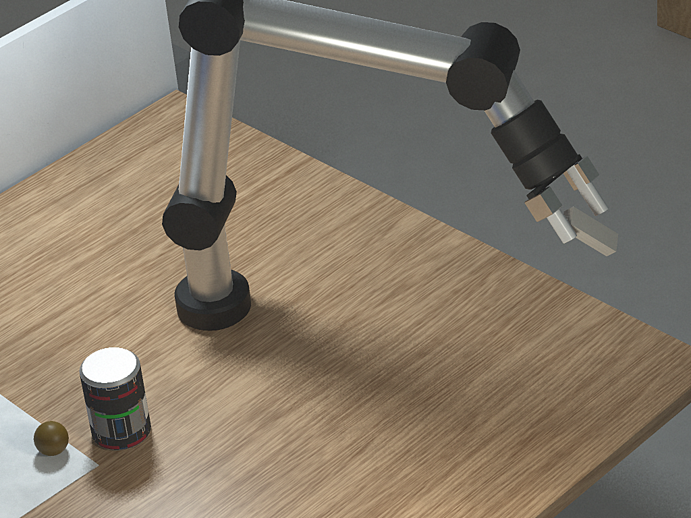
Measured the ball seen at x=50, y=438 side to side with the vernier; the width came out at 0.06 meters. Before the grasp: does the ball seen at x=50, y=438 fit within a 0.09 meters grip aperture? yes
